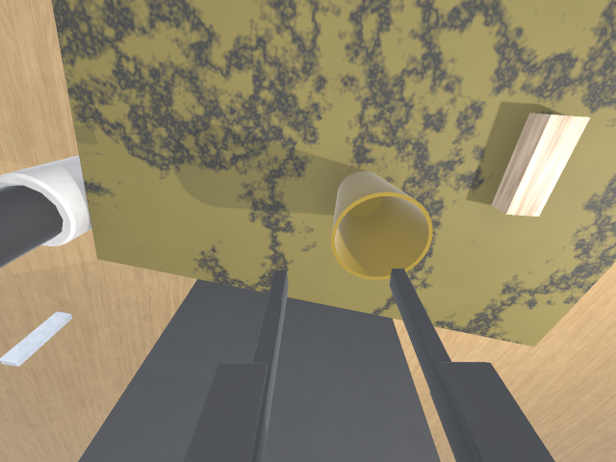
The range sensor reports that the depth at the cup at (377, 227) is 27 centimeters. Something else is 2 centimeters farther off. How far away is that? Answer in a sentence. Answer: That would be 29 centimeters.
